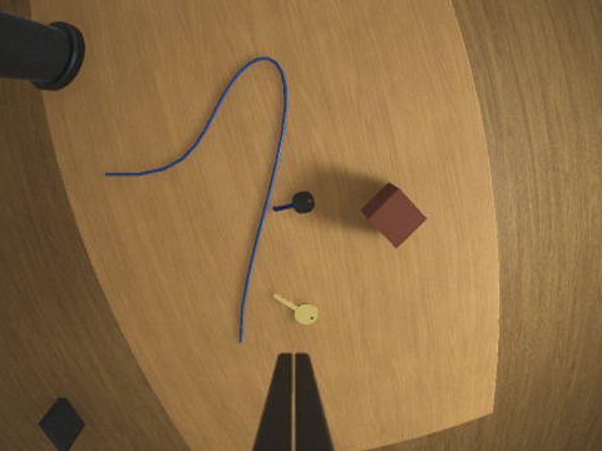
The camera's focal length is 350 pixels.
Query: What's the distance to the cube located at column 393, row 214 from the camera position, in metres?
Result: 0.335 meters
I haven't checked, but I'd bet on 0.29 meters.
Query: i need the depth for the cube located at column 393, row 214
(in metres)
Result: 0.335 meters
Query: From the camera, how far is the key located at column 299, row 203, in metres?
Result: 0.375 meters
